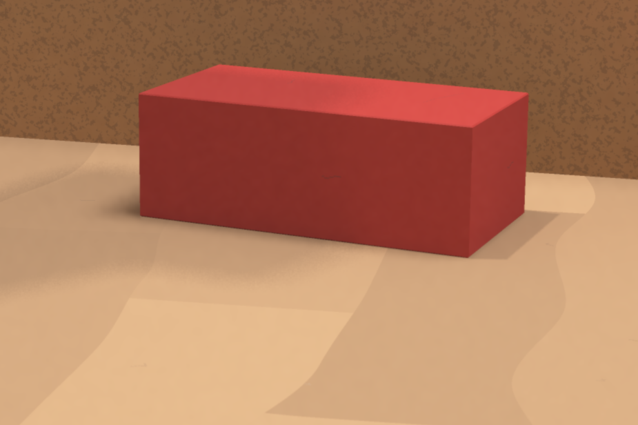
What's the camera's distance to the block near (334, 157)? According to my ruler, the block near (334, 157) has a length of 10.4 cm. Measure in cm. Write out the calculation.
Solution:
Real span = 10.4 cm (your figure)
Opposite edges: (139, 142), (525, 177)
Apparent span = √((525 − 139)² + (177 − 142)²) = 388 px
Focal length ≈ 1790 px
Depth = focal length × real span ÷ apparent span = 1790 × 10.4 ÷ 388 = 48.0 cm
